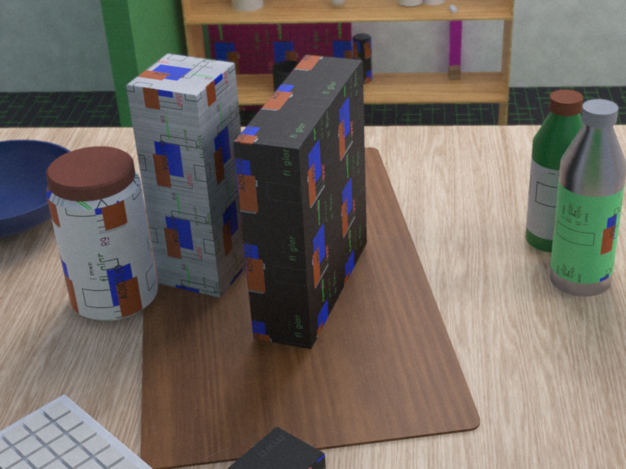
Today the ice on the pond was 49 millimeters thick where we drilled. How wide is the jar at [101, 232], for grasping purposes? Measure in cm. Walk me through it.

Distance from the camera ≈ 93.7 cm
Edges: (57, 241), (147, 226)
Apparent size = √((147 - 57)² + (241 - 226)²) = 91 px
Focal length ≈ 1030 px
Actual size = distance from the camera × apparent size / focal length = 93.7 × 91 / 1030 = 8.3 cm
